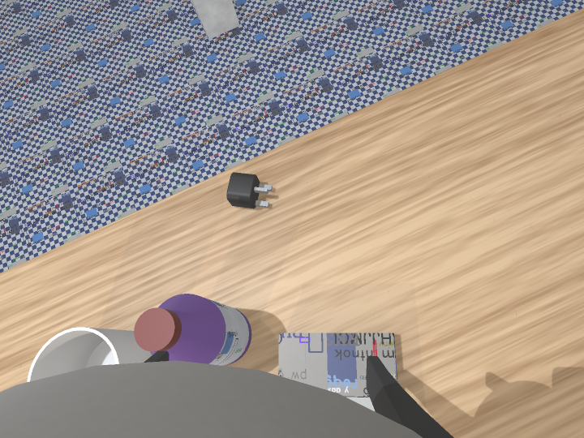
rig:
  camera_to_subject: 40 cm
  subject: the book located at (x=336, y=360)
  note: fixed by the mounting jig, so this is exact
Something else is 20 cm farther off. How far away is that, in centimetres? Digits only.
60

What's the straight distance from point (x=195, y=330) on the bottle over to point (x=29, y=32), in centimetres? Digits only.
218.2

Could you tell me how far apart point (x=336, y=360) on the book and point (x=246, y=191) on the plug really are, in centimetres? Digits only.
21.3

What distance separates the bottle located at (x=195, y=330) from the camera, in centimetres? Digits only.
30.2

